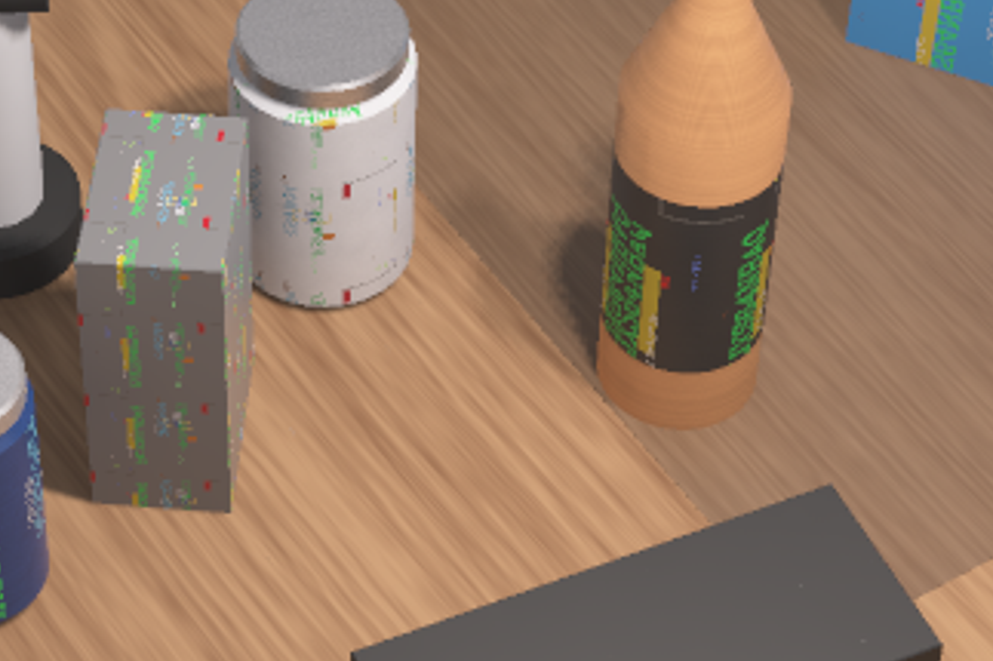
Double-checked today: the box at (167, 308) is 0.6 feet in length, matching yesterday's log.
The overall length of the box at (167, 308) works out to 0.6 feet.
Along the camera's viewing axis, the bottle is 4.6 feet out.
